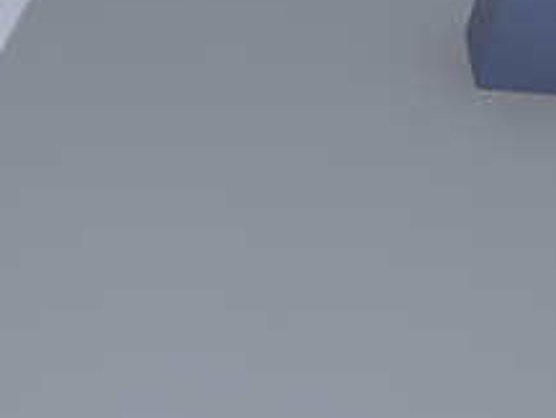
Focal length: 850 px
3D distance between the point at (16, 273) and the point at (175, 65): 3.7 inches
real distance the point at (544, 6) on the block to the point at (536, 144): 1.6 inches
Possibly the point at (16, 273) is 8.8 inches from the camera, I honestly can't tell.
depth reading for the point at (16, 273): 8.1 inches
